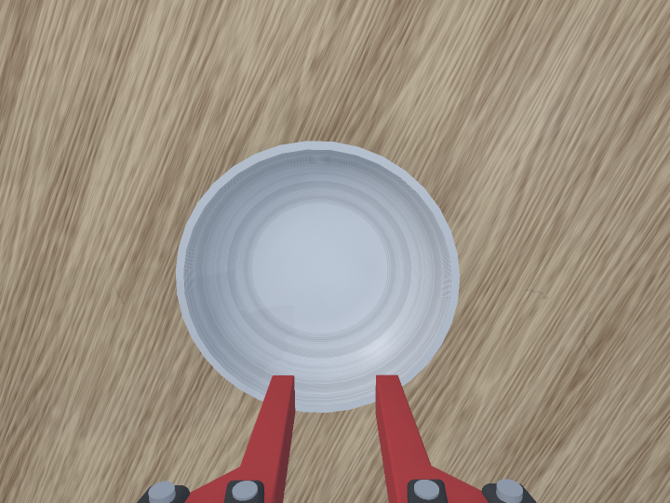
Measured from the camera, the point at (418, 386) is 22 cm away.
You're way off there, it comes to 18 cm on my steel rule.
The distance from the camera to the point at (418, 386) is 18 cm.
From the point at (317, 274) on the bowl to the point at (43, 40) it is 11 cm.
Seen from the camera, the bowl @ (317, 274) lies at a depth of 17 cm.
